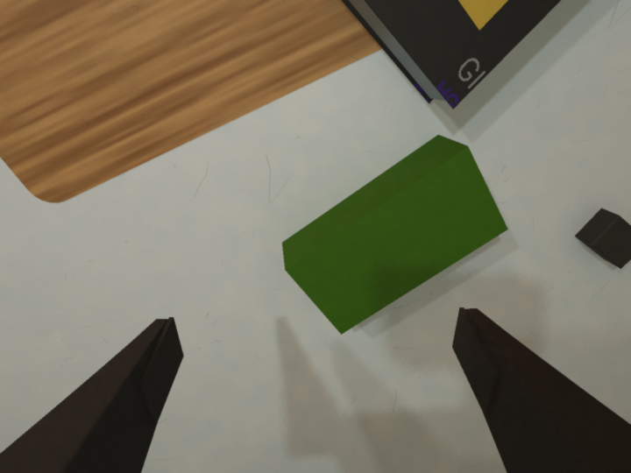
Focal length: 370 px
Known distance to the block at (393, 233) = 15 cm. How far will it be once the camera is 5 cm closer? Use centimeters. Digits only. 10
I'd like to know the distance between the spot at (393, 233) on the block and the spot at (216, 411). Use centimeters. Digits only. 14.8
